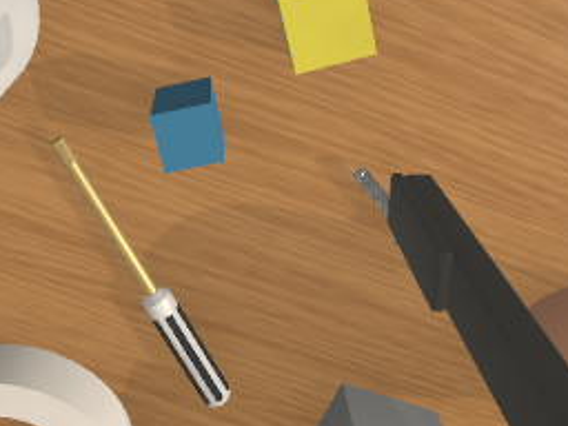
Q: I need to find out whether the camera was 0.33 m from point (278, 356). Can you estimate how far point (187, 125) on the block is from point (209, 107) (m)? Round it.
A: around 0.01 m
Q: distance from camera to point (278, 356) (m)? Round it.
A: around 0.31 m
